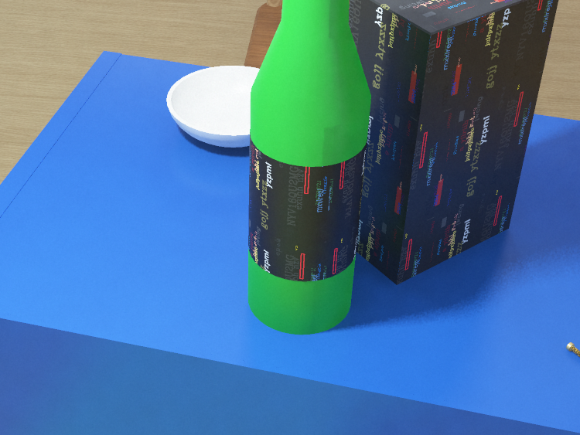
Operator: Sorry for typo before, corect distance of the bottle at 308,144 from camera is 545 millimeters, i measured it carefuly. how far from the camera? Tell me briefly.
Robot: That's 545 millimeters.
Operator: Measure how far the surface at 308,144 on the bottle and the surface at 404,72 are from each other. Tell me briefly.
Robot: It comes to 83 millimeters.
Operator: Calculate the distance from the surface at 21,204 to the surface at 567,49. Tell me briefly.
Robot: 2615 millimeters
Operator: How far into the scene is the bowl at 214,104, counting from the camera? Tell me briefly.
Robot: The camera is 830 millimeters from the bowl at 214,104.
